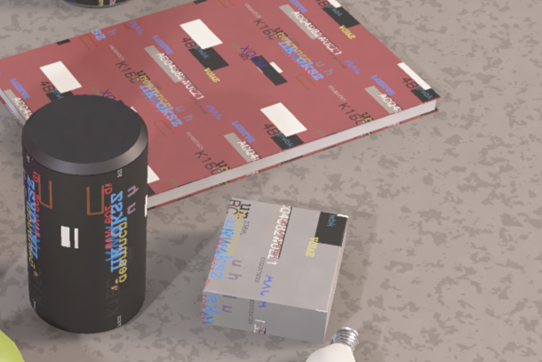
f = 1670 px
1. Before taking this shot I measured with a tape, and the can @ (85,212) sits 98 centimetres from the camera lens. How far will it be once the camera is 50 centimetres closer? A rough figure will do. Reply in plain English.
Going by the figure you gave, it's 48 centimetres.
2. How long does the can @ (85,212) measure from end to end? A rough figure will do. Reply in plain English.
15 centimetres.
